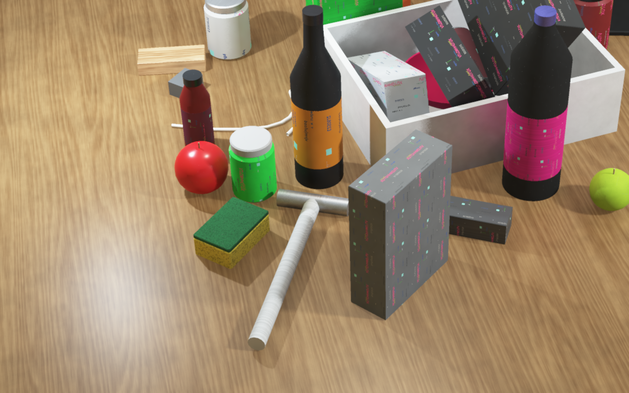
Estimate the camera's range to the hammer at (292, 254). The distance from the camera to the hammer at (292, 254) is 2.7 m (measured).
2.7 m
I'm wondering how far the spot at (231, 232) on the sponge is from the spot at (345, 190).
0.3 m
